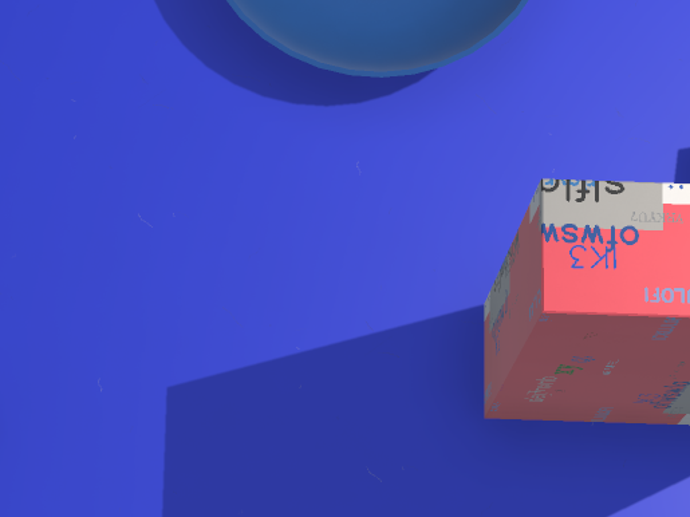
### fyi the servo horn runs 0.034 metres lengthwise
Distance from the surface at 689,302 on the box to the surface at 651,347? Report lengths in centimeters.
5.4 cm.

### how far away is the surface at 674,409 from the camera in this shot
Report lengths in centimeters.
124.3 cm.

